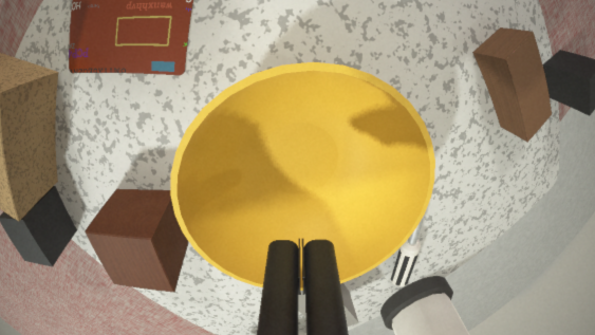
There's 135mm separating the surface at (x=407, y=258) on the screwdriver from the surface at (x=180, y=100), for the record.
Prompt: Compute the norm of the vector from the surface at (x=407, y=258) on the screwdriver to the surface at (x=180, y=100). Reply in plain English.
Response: It's 135mm, as stated.

